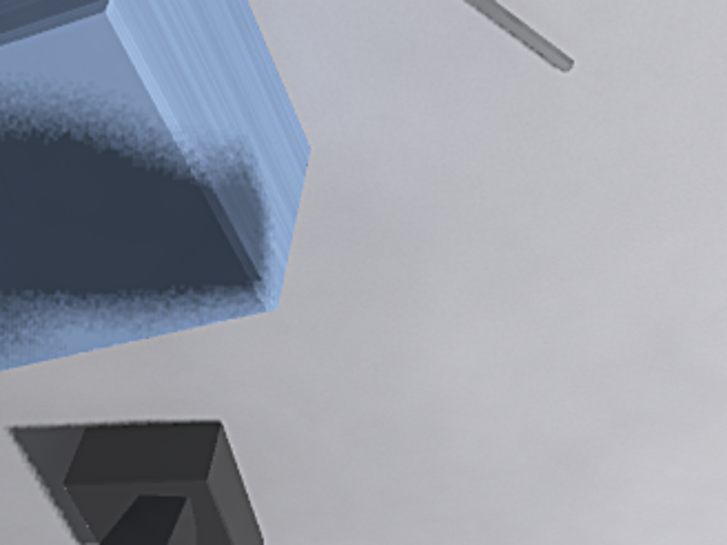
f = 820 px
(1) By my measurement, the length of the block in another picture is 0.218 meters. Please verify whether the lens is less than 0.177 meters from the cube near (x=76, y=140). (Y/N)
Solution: Y
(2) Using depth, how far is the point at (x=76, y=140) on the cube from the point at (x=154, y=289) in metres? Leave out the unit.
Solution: 0.028
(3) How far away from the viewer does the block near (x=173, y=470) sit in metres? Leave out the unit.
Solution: 0.229
